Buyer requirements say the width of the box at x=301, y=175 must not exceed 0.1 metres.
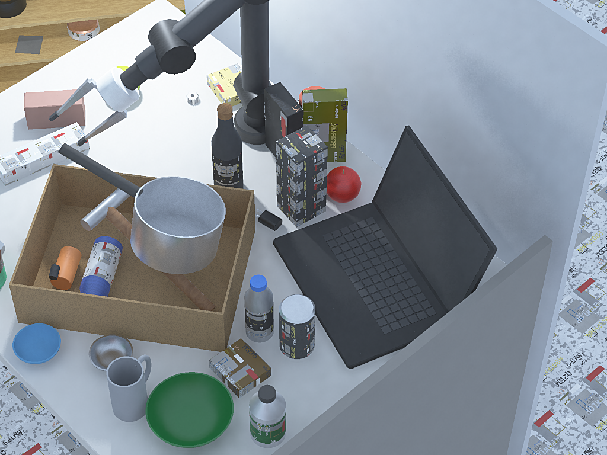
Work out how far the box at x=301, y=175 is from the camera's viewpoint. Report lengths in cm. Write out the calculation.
True size ≈ 9.8 cm
Endpoints: (276, 176), (326, 176)
Size in the image = 326 - 276 = 50 px
Focal length ≈ 1500 px
Depth = focal length * true size / size in the image = 1500 * 9.8 / 50 = 294.0 cm
